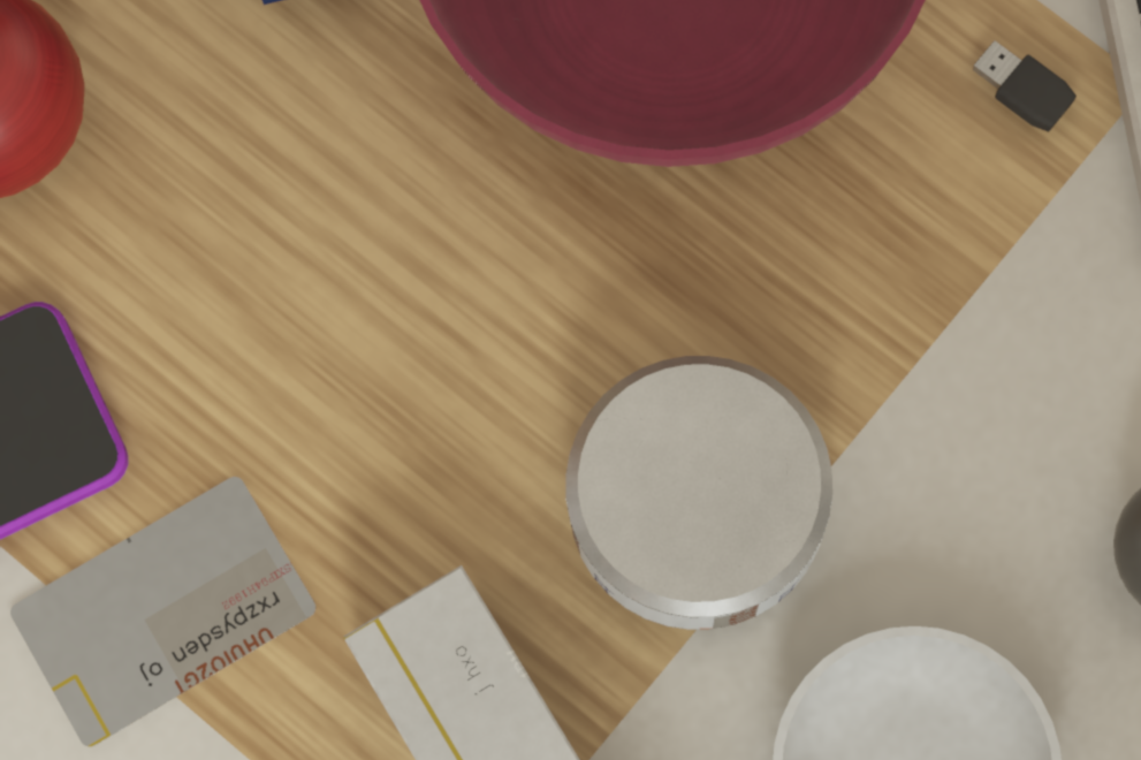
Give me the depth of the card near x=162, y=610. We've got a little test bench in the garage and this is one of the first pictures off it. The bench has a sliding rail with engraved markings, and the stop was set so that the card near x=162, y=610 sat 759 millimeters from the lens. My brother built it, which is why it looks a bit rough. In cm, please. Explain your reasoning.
Depth ≈ 75.9 cm (your figure)
So the depth is 75.9 cm.
